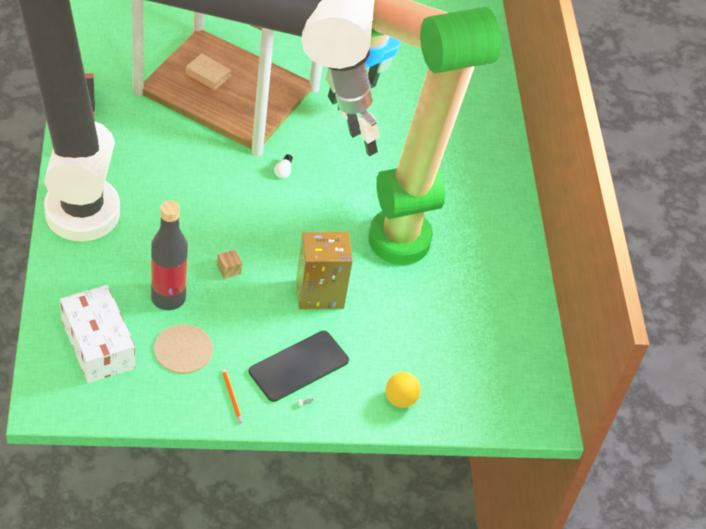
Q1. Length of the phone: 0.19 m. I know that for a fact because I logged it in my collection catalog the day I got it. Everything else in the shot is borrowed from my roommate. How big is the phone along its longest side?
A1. 0.19 m

